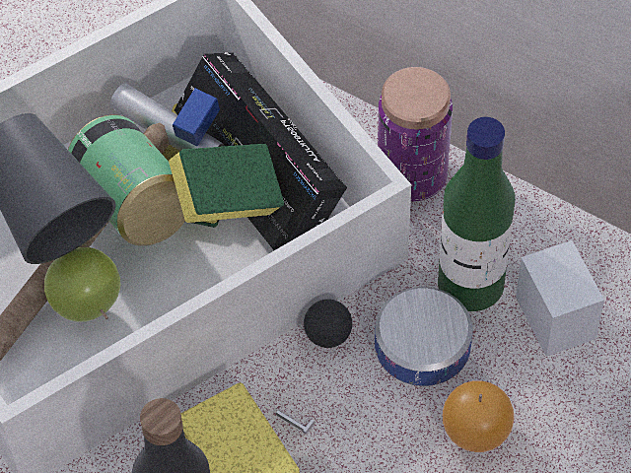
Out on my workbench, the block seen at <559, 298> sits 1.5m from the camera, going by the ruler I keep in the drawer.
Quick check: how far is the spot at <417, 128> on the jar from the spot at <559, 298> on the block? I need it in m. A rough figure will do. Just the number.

0.2

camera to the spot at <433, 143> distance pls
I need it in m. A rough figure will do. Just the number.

1.6

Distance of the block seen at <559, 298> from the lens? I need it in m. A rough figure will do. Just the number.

1.5

